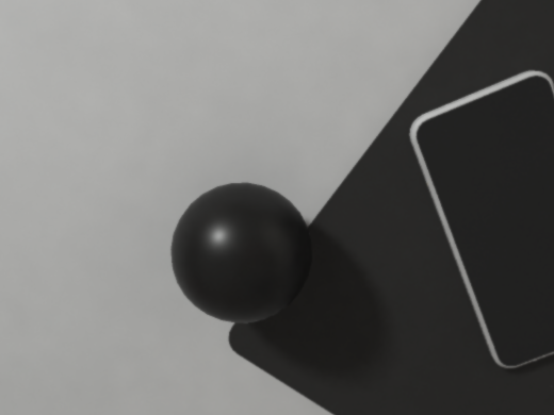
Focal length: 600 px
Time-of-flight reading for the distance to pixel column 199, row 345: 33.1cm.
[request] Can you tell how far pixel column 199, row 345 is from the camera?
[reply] 33.1cm.
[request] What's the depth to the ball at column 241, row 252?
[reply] 24.8cm.
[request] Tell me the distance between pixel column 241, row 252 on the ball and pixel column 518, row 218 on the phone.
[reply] 14.5cm.
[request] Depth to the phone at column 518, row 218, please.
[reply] 29.8cm.
